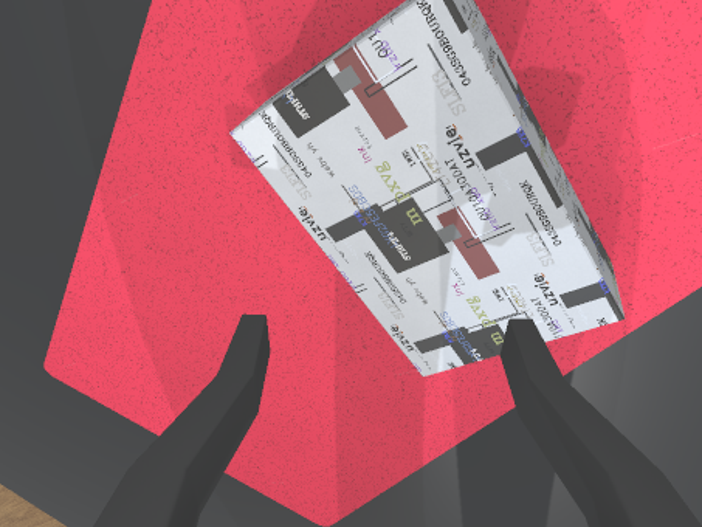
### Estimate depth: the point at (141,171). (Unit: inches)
About 10 inches.

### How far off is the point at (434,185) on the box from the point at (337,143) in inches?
About 1.4 inches.

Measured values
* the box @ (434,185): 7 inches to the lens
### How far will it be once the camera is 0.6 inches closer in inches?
6.4 inches.

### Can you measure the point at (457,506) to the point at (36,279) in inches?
About 12.2 inches.

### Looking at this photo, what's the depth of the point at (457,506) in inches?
About 14 inches.

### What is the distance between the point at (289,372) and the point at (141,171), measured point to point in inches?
About 5.6 inches.

